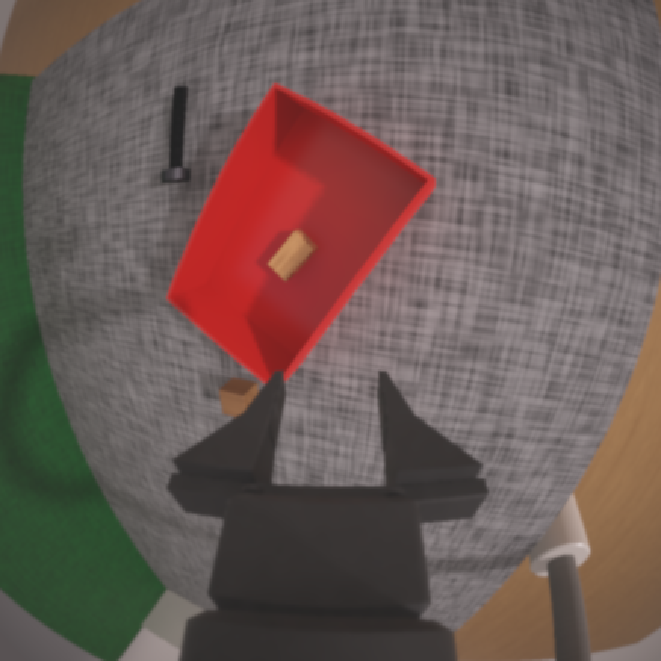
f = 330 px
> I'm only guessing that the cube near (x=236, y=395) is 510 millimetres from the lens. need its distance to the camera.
Approximately 321 millimetres
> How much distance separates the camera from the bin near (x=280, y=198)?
Approximately 267 millimetres
